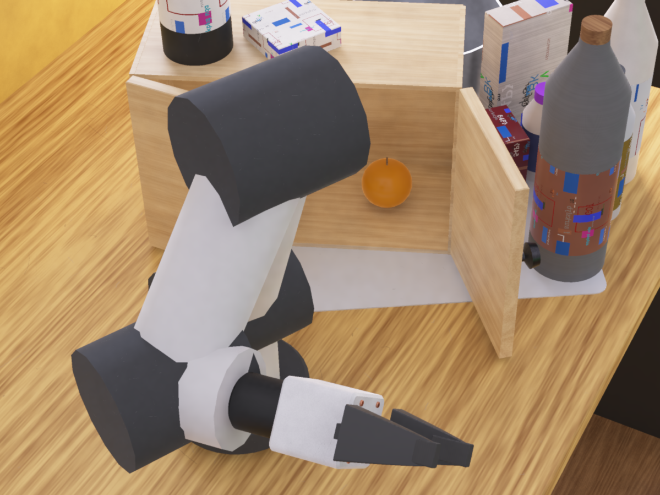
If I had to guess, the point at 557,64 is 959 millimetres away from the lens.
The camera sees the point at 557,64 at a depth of 1637 millimetres.
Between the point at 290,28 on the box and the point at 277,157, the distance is 452 millimetres.
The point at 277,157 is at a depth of 985 millimetres.
